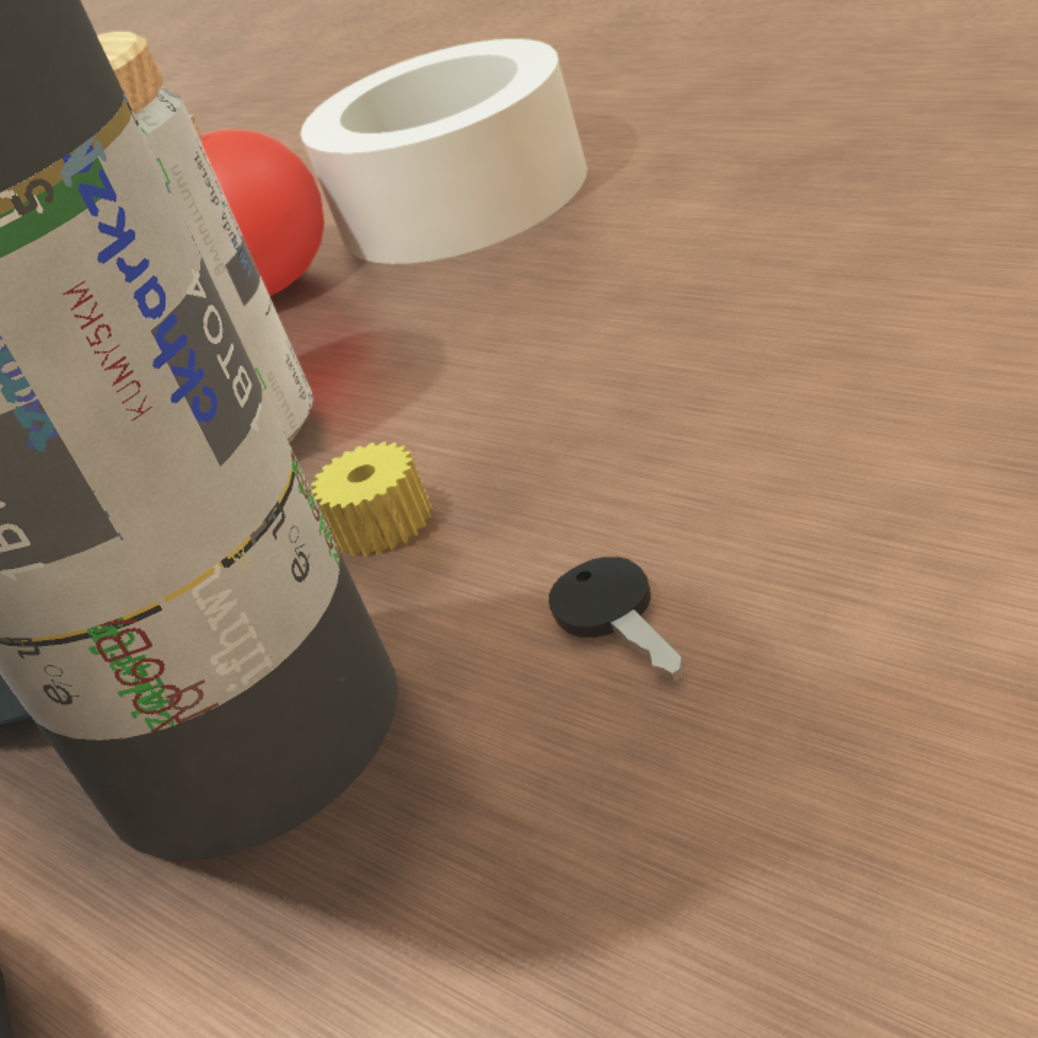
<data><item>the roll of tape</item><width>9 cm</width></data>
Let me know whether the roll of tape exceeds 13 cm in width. no
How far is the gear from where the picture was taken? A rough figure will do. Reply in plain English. It's 31 cm away.
